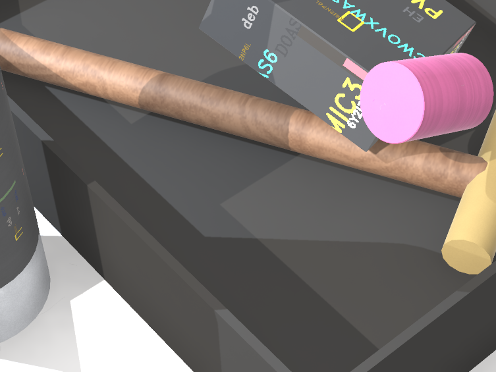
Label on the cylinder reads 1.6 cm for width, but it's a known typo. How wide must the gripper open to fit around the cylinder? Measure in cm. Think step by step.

Distance ≈ 61.1 cm
Opposite edges: (418, 57), (434, 135)
Span in the image = √((434 − 418)² + (135 − 57)²) = 80 px
Focal length ≈ 1230 px
Real span = distance × span in the image ÷ focal length = 61.1 × 80 ÷ 1230 = 4.0 cm
